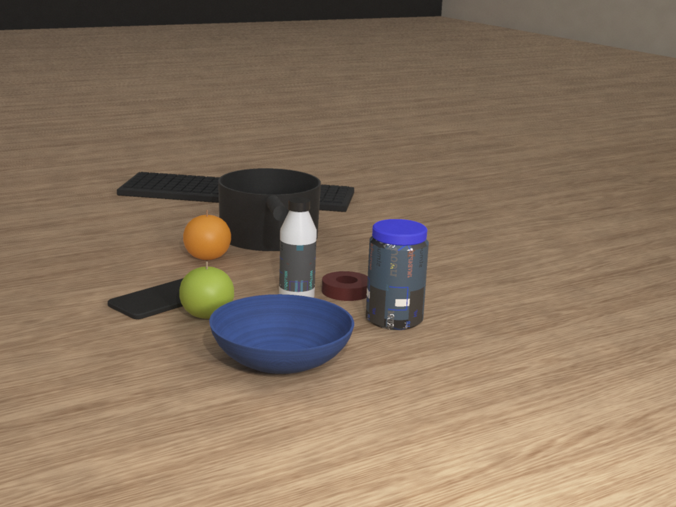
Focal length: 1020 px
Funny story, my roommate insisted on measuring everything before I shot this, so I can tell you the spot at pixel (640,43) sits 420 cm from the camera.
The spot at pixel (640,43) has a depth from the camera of 420 cm.
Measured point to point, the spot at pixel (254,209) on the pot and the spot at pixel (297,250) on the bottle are 23 cm apart.
